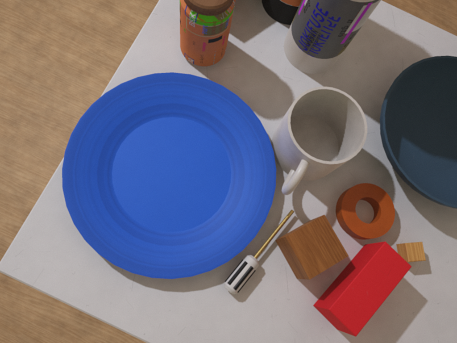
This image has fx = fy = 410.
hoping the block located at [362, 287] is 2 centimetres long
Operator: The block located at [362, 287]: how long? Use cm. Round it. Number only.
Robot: 11
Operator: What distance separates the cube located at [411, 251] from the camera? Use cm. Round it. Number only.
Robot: 48
